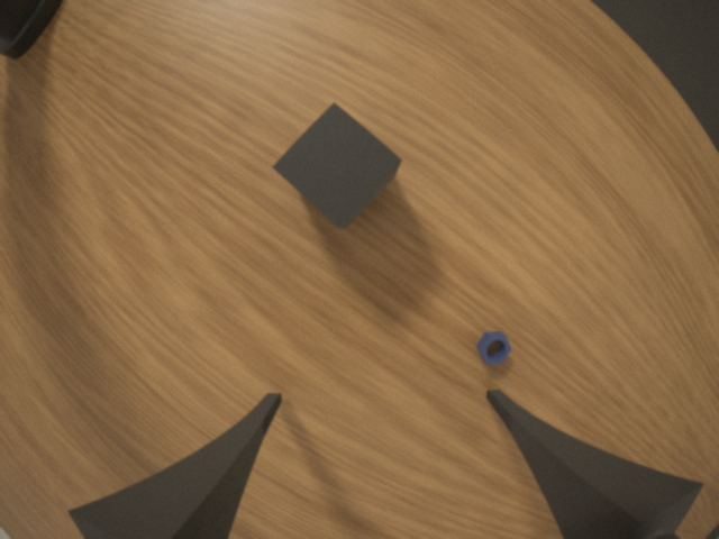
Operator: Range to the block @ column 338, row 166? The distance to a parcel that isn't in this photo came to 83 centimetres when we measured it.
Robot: Approx. 10 centimetres
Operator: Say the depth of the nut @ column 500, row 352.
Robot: Approx. 13.2 centimetres
